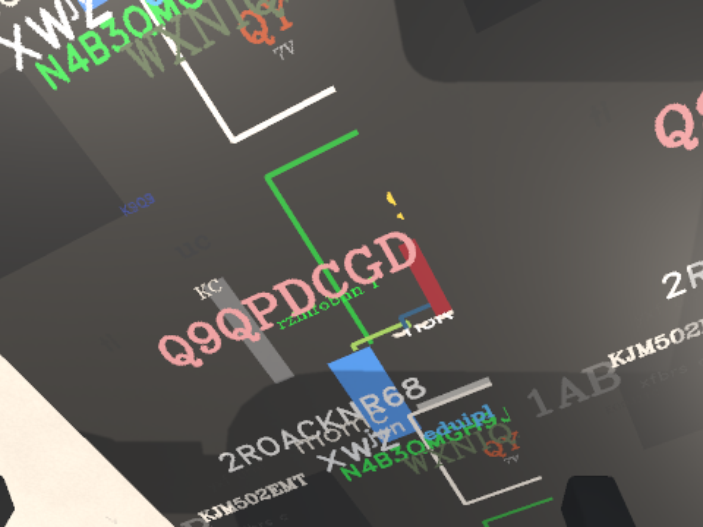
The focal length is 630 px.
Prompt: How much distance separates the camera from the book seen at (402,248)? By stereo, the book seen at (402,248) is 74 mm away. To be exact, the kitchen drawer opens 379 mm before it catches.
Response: 74 mm

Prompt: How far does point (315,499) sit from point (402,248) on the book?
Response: 45 mm

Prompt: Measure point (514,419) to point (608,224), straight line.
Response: 31 mm

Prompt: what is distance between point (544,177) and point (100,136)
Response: 48 mm

